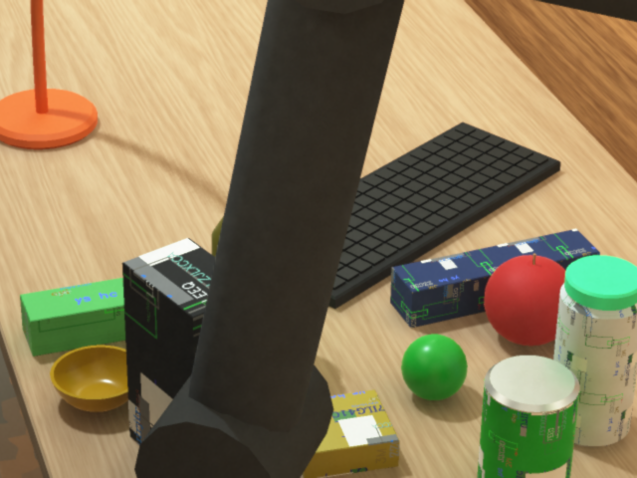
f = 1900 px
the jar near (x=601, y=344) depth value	60 inches
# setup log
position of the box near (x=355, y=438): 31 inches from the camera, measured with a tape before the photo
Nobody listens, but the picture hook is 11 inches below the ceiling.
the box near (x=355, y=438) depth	31 inches
